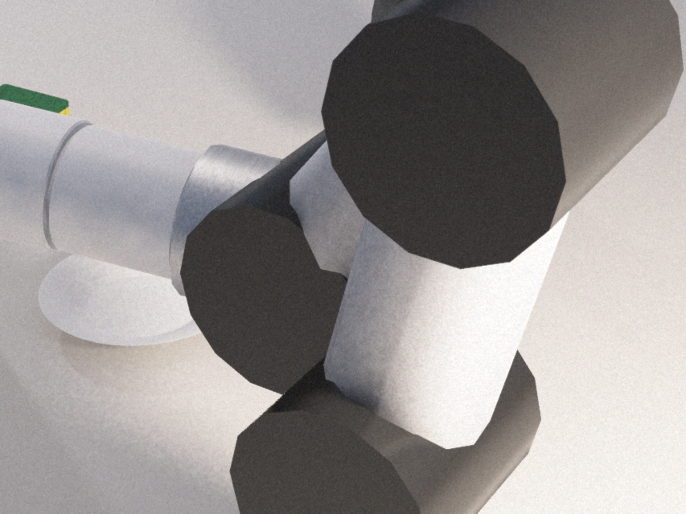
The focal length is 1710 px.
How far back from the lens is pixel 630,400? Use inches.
42.9 inches
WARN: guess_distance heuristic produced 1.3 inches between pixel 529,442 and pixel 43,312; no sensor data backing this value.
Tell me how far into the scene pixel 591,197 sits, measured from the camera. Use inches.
51.9 inches
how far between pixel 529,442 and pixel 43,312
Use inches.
17.3 inches
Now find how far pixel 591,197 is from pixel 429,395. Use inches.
24.5 inches
